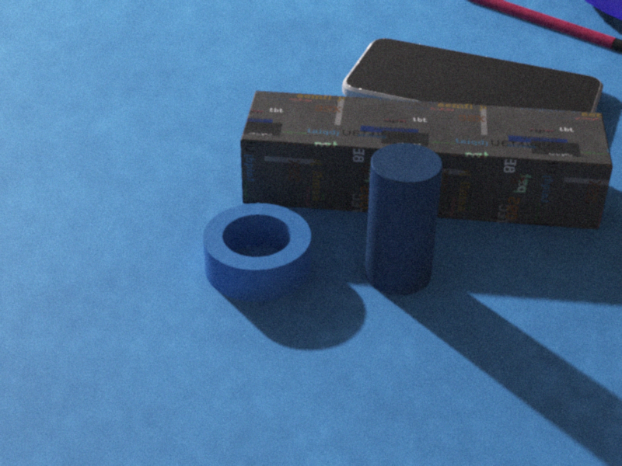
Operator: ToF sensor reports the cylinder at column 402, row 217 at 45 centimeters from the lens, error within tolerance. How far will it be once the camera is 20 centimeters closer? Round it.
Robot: It works out to 25 centimeters.
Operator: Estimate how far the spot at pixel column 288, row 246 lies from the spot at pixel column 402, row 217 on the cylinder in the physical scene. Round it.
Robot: Measured in 3D, the distance from the spot at pixel column 402, row 217 on the cylinder to the spot at pixel column 288, row 246 is 6 centimeters.
